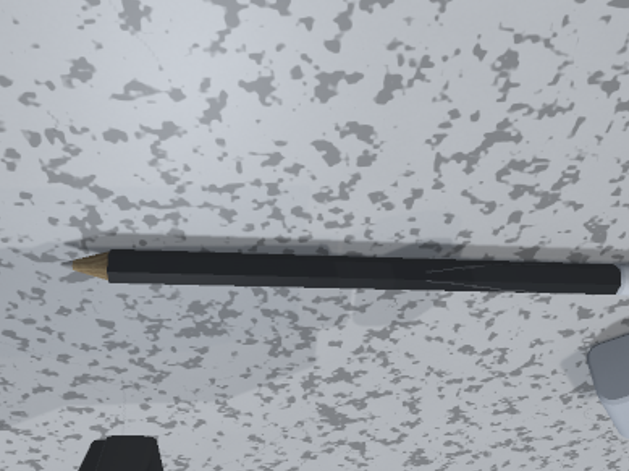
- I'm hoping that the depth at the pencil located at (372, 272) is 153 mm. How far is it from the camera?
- 182 mm.
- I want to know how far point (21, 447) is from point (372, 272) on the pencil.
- 140 mm.
